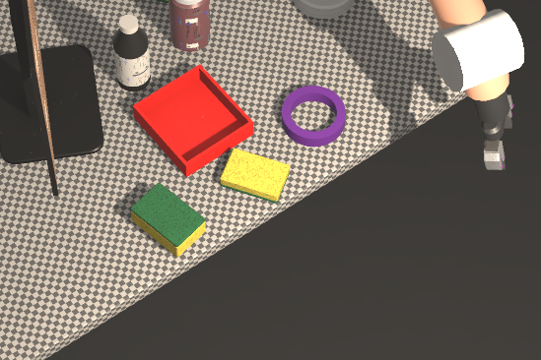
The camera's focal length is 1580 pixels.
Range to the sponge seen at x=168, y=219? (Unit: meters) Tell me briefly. Estimated at 2.47 meters.
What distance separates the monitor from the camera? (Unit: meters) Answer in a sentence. The camera is 2.64 meters from the monitor.
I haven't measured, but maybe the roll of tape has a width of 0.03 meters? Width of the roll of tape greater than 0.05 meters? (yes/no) yes
